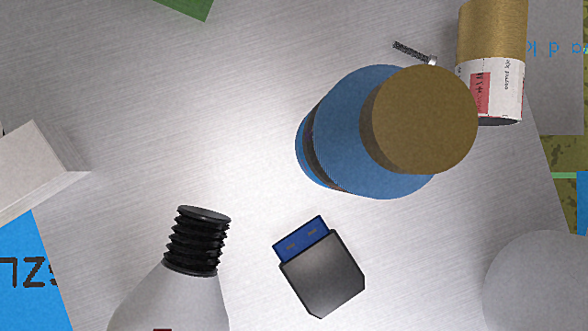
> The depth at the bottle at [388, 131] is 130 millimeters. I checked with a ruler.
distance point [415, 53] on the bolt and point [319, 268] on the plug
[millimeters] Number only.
160
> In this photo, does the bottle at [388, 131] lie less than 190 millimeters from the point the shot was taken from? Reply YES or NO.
YES.
